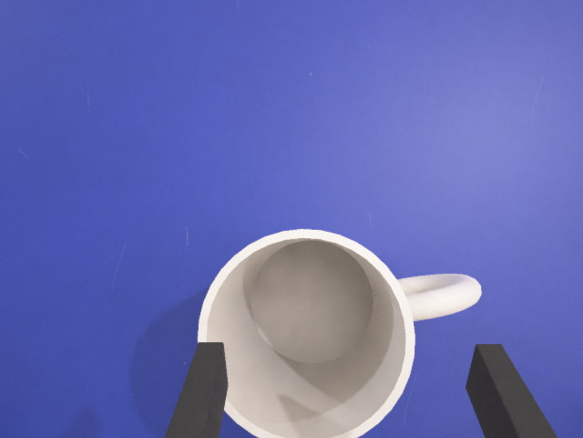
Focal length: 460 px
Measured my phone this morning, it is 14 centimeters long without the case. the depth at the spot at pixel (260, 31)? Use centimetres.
27 centimeters
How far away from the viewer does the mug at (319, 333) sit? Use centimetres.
25.4 centimeters
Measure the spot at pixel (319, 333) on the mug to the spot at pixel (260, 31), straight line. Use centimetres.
17.8 centimeters
